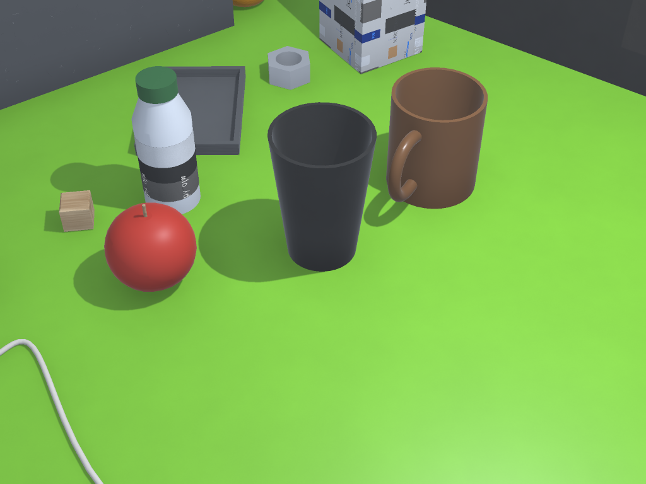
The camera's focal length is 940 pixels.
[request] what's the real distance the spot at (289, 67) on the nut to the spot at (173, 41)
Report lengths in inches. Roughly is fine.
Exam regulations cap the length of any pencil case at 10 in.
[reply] Just about 5 in.
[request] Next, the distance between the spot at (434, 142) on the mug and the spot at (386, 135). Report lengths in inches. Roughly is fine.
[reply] Straight line: 5 in.
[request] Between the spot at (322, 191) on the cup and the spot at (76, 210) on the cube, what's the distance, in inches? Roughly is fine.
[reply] They're about 8 in apart.
